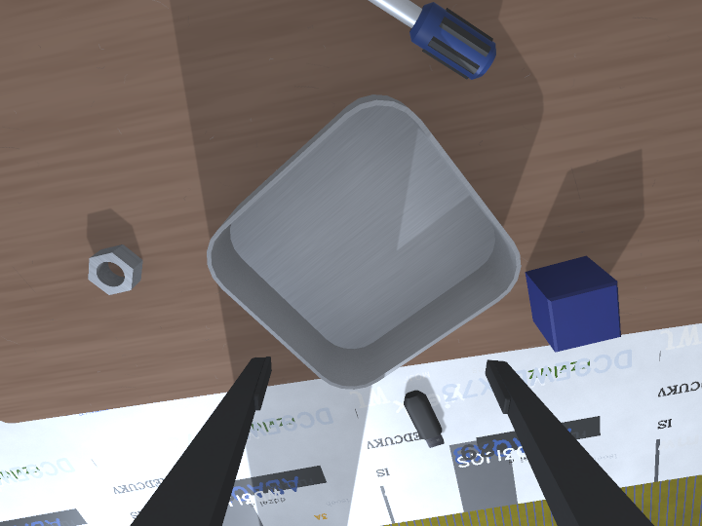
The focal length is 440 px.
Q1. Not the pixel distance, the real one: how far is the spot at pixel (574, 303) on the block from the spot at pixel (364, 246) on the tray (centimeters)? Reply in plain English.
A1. Close to 12.2cm.

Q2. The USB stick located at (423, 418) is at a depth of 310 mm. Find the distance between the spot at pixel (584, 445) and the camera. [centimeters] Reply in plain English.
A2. The depth is 33.3cm.

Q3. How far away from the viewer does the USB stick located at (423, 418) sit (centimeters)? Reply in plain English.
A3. 31cm from the camera.

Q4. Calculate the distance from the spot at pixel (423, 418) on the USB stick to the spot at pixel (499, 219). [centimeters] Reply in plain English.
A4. Straight line: 15cm.

